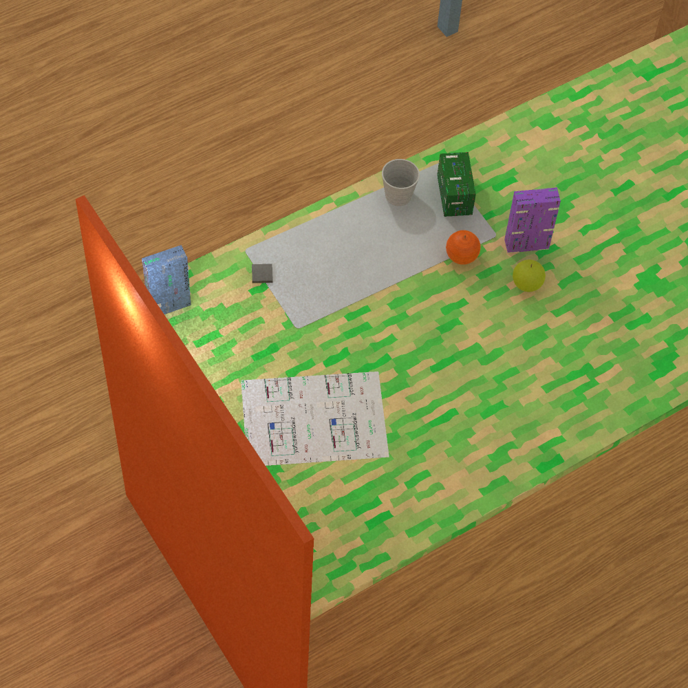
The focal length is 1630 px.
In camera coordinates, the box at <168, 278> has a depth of 347cm.
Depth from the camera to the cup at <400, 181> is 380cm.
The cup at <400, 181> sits 380cm from the camera.
